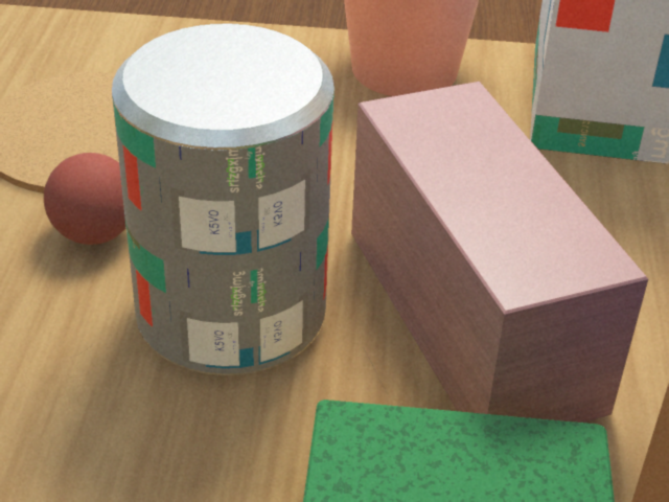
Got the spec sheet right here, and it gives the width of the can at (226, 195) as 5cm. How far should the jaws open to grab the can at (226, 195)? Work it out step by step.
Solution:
Actual size ≈ 5.0 cm, as given
Answer: 5.0 cm
